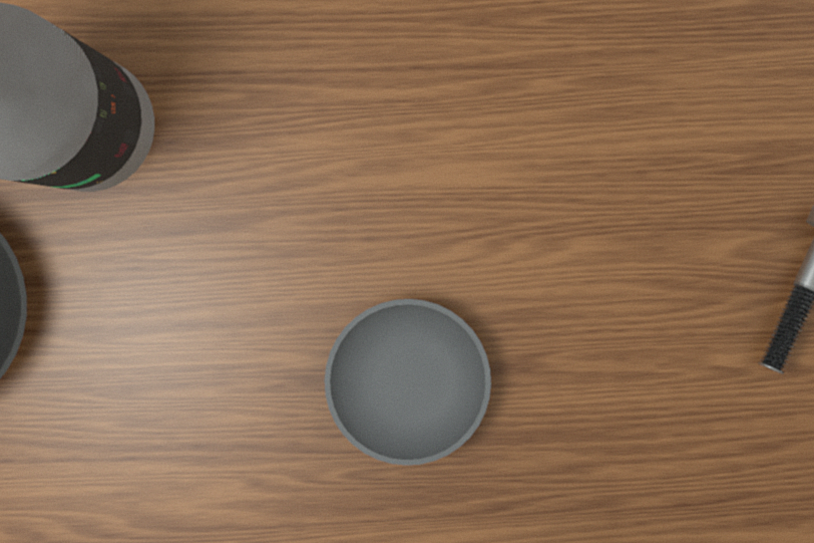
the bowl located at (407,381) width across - 91 millimeters.
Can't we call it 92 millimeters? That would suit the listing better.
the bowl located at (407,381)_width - 91 millimeters.
